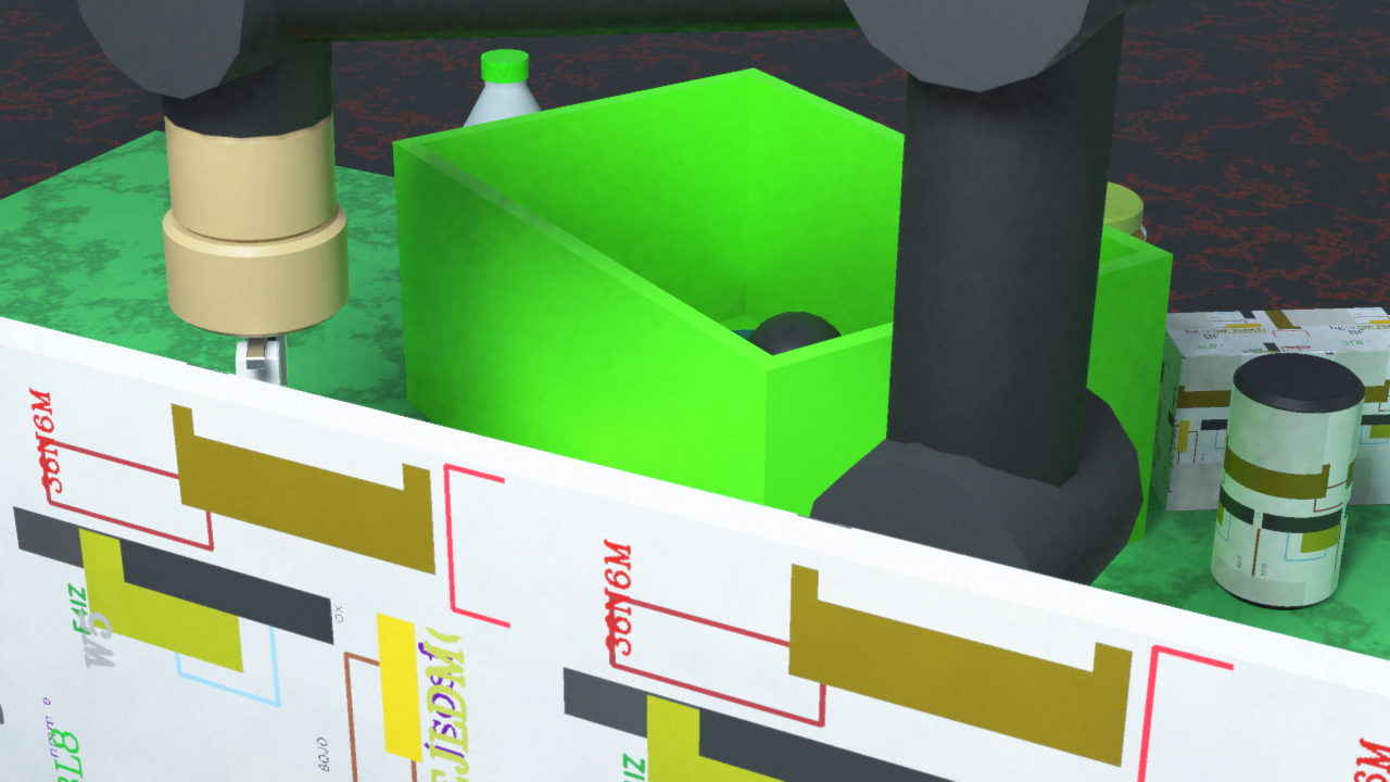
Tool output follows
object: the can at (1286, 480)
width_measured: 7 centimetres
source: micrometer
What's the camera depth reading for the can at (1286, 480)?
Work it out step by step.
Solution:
Actual span ≈ 7.0 cm (given)
Endpoints: (1221, 472), (1350, 490)
Span in the image = √((1350 − 1221)² + (490 − 472)²) = 130 px
Focal length ≈ 2280 px
Depth = focal length × actual span / span in the image = 2280 × 7.0 / 130 = 122.8 cm
